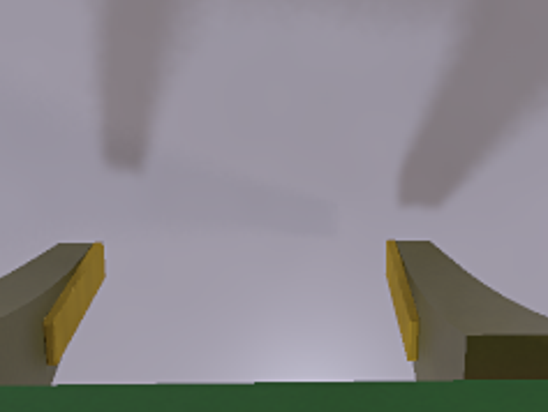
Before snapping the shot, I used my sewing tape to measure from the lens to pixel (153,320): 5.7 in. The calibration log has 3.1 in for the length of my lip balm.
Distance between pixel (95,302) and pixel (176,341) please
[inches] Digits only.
0.6
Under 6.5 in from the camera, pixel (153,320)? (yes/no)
yes
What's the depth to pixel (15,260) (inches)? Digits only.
5.7
